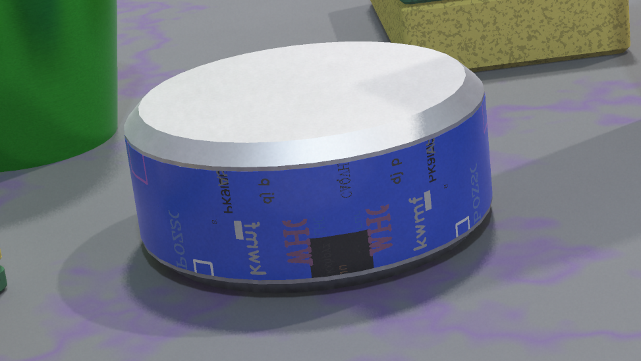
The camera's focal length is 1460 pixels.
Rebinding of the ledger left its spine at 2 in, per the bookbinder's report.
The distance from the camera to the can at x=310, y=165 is 12 in.
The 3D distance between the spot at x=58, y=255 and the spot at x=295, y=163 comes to 3.1 in.
